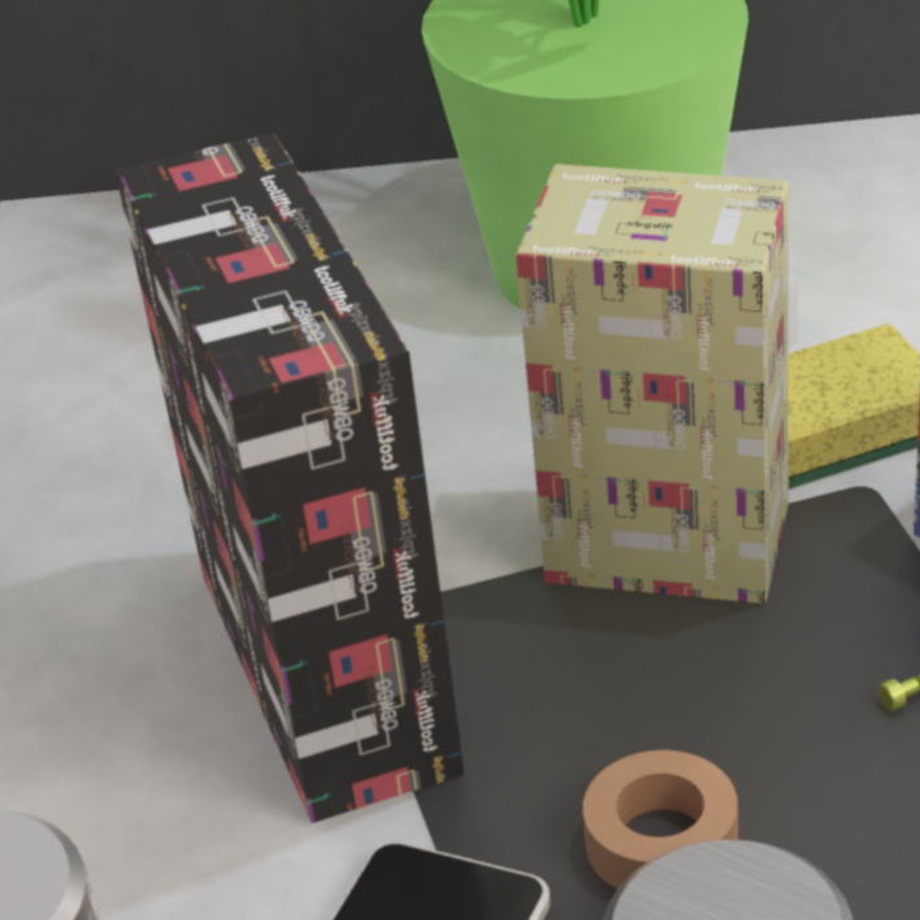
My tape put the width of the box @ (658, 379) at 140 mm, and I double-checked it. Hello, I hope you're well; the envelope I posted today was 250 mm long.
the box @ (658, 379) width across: 140 mm
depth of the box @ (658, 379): 1163 mm
